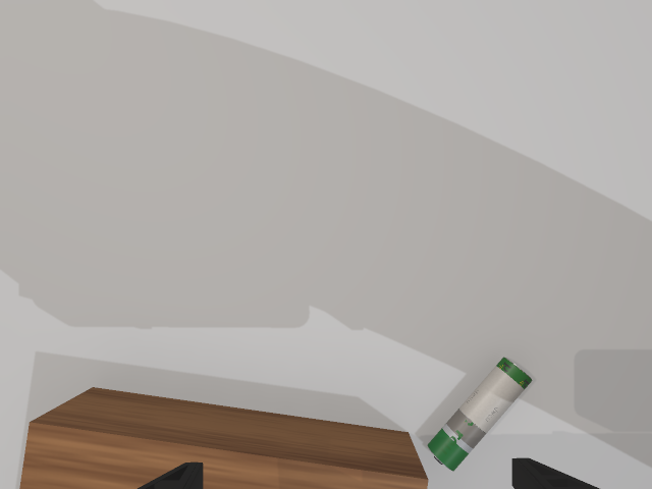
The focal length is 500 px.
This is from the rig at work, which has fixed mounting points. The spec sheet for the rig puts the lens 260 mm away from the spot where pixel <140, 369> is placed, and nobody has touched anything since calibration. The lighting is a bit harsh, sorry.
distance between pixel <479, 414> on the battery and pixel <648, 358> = 95 mm
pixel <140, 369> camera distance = 260 mm
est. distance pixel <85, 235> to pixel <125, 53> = 98 mm
